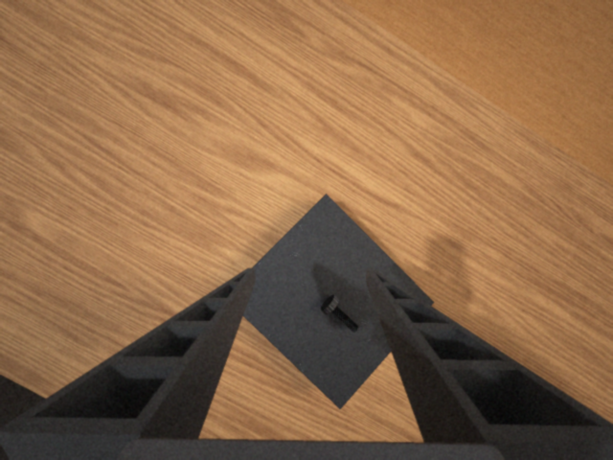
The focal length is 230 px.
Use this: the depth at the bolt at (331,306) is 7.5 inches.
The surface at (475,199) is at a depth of 10.6 inches.
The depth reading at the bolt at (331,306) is 7.5 inches.
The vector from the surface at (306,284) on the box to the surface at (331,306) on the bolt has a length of 1.2 inches.
